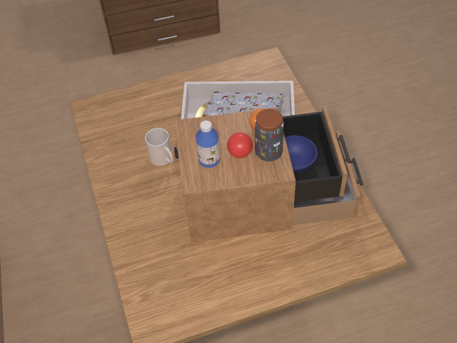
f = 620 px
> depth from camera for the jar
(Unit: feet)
5.4
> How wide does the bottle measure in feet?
0.2
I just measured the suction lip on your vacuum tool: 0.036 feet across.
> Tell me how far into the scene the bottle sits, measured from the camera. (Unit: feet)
5.4
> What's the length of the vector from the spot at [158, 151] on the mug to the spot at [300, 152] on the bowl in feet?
1.5
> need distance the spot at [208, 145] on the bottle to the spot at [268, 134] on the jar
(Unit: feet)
0.5
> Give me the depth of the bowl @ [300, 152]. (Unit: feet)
6.2
